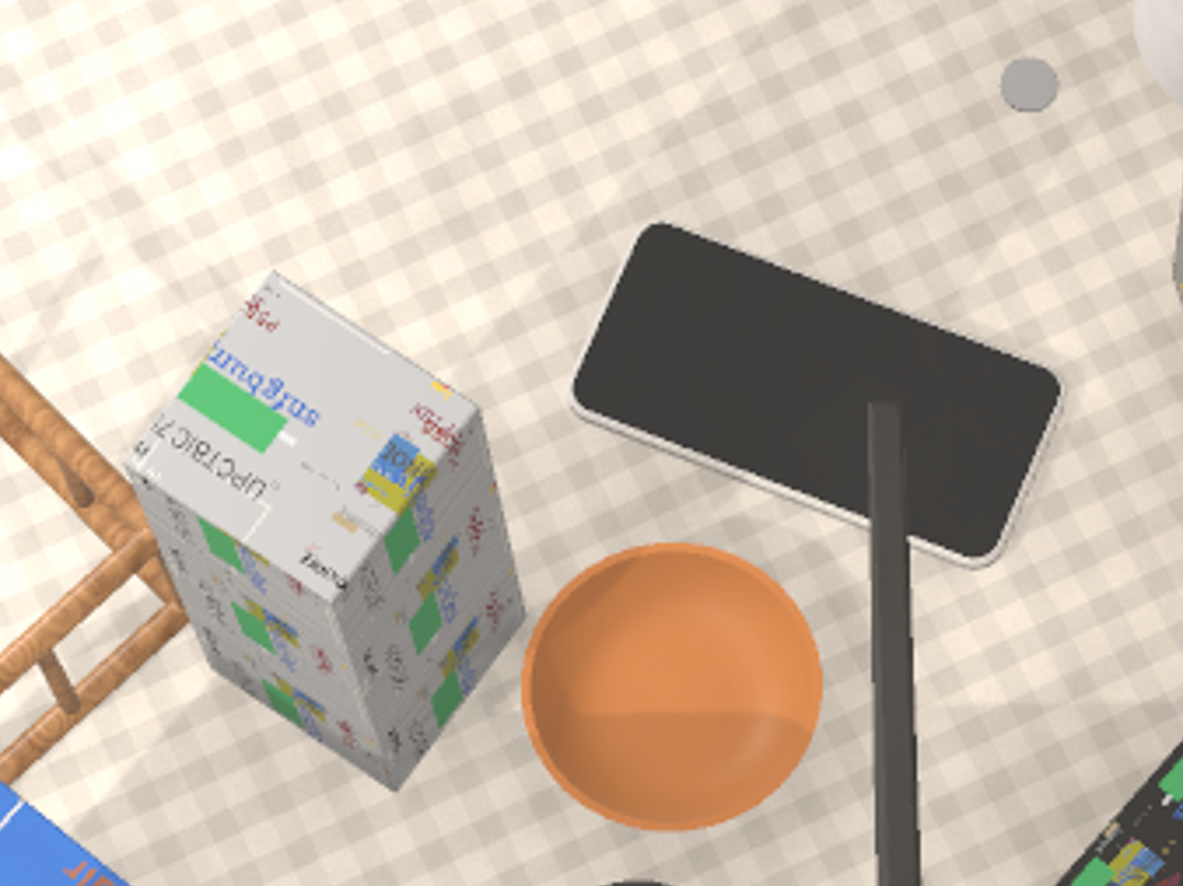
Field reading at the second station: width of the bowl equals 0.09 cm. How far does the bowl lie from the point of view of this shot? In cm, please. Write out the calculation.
0.09 cm can't be right, so I'll go by the picture.
True span ≈ 9.3 cm
Edge pixels: (523, 688), (820, 688)
Span in pixels = 820 − 523 = 297 px
Focal length ≈ 5430 px
Depth = focal length × true span / span in pixels = 5430 × 9.3 / 297 = 170.0 cm
